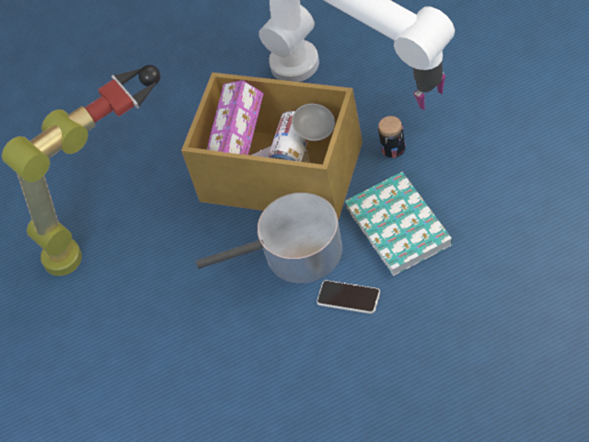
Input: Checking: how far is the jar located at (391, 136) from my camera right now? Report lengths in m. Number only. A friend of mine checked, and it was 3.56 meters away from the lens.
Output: 3.56
